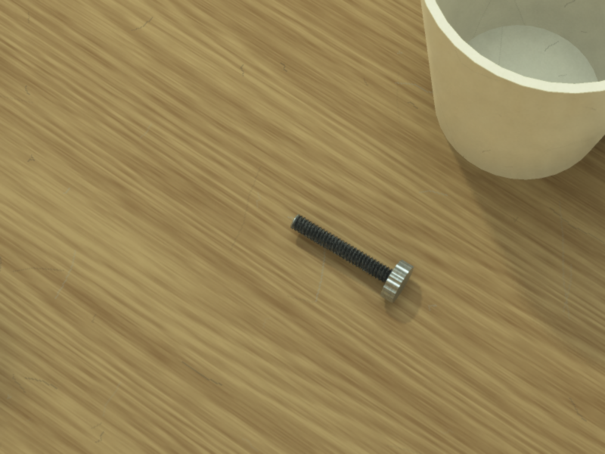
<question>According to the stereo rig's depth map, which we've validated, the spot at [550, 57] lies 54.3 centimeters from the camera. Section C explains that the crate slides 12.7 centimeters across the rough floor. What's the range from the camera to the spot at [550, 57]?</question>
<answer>According to the information above, 54.3 centimeters.</answer>
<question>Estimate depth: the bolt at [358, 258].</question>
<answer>The camera is 51.1 centimeters from the bolt at [358, 258].</answer>
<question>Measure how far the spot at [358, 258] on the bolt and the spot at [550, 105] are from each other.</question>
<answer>Straight line: 9.7 centimeters.</answer>
